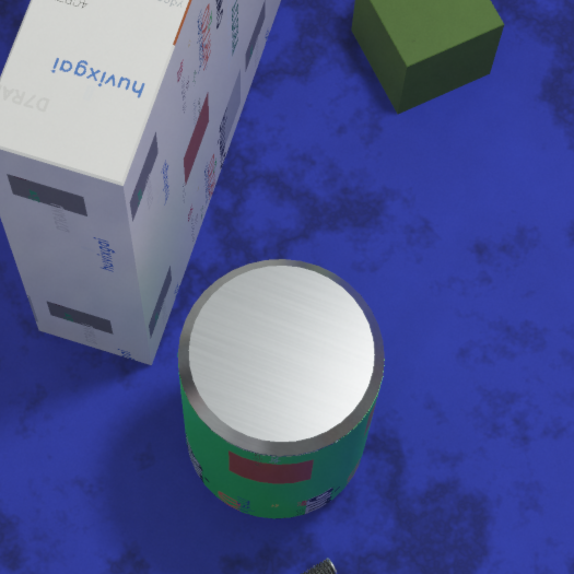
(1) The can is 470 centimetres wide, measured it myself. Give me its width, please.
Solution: About 7 centimetres, going by the photo. Is 470 centimetres a typo?
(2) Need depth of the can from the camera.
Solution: 63 centimetres
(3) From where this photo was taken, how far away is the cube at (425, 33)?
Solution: 74 centimetres
